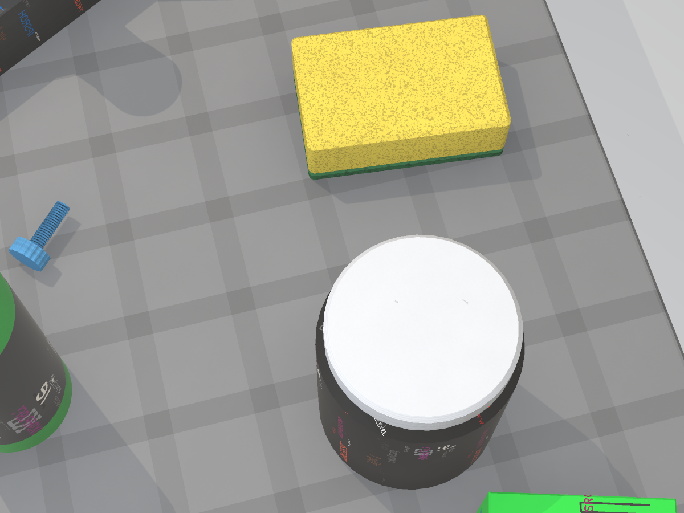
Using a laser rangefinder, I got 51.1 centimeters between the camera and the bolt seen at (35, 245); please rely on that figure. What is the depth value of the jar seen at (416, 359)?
around 40.1 centimeters
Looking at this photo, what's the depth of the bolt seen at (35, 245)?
51.1 centimeters
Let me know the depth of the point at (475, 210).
around 53.7 centimeters
